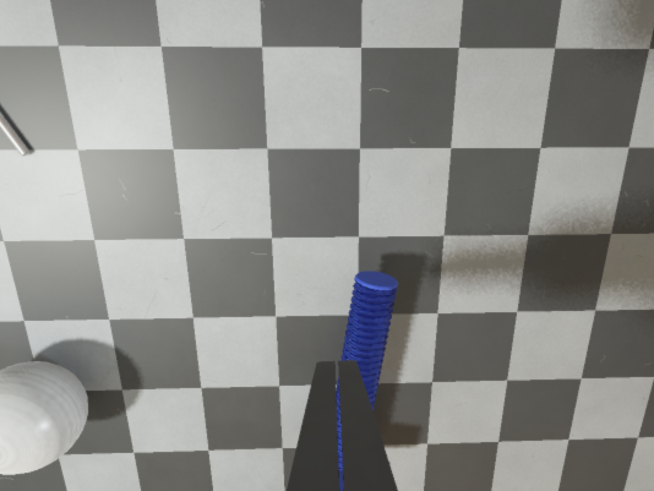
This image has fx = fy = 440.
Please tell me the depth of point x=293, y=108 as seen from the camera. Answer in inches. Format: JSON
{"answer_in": 6.1}

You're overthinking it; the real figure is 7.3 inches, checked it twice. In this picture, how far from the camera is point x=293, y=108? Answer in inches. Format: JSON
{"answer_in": 7.3}

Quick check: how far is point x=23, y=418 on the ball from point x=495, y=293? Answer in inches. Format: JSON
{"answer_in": 8.4}

